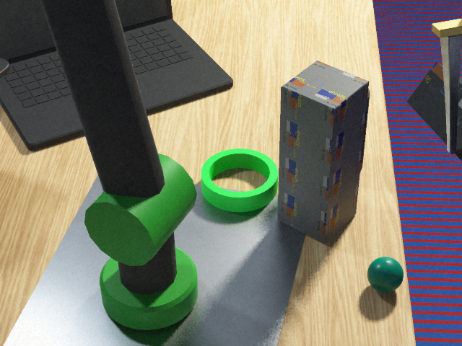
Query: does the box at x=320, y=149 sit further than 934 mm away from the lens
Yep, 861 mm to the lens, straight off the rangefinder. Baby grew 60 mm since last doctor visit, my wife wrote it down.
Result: No.
